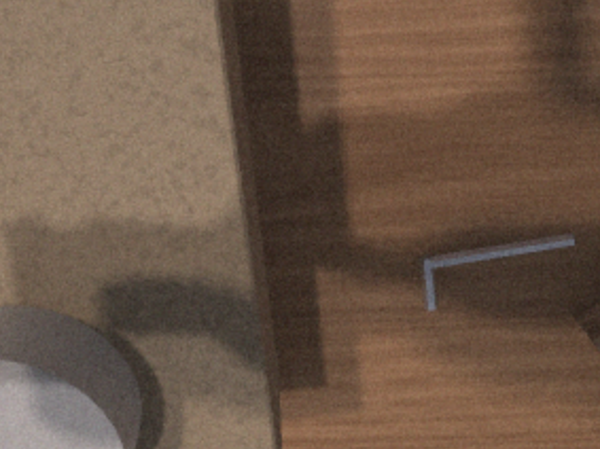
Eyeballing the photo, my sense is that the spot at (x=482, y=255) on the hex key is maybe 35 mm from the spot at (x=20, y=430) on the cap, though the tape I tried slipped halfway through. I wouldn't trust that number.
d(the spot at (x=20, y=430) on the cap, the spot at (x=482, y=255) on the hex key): 132 mm.
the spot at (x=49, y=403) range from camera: 136 mm.
